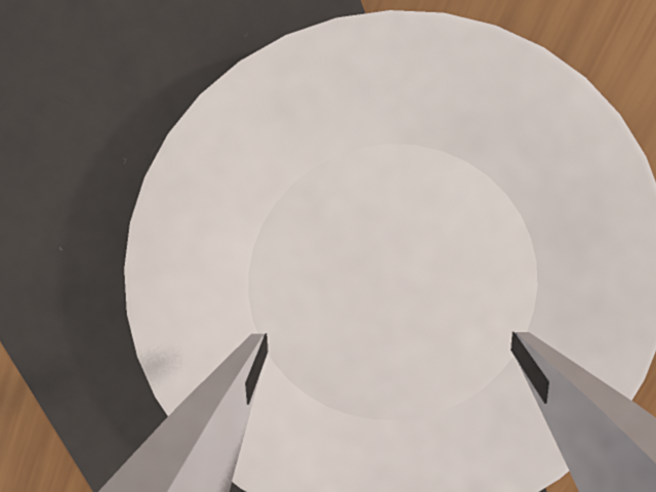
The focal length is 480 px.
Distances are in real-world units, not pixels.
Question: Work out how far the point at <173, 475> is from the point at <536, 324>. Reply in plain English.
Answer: Close to 212 mm.

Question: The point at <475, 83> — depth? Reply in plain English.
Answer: I'd say 211 mm.

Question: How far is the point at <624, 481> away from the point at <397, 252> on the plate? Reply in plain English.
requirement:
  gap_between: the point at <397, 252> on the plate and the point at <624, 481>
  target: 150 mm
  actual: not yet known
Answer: Straight line: 158 mm.

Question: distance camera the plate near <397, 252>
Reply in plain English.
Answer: About 241 mm.

